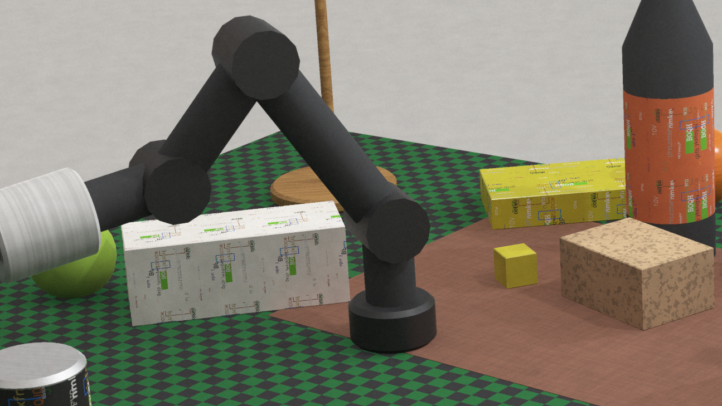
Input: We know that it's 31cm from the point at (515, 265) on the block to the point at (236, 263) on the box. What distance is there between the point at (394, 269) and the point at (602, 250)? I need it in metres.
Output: 0.23 m
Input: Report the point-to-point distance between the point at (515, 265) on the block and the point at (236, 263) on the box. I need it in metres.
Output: 0.31 m
